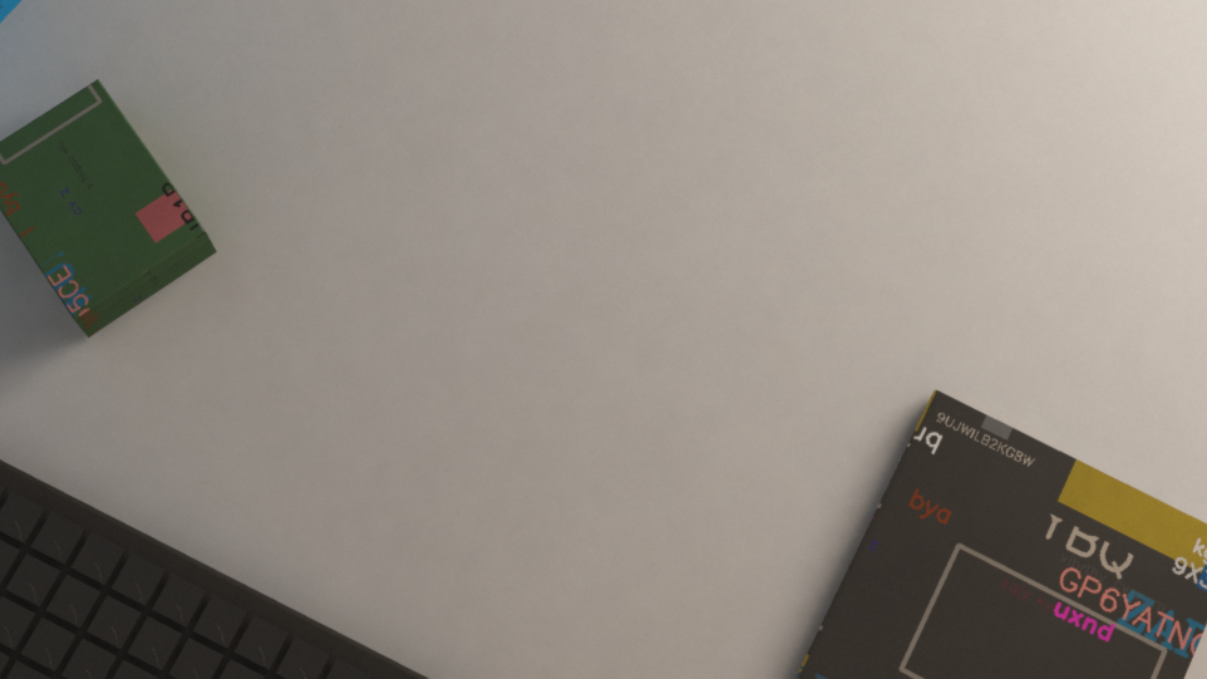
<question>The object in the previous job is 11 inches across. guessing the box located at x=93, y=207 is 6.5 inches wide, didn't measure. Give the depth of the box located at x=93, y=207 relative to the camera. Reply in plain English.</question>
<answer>36.7 inches or so.</answer>
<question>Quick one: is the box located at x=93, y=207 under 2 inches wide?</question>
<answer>no</answer>
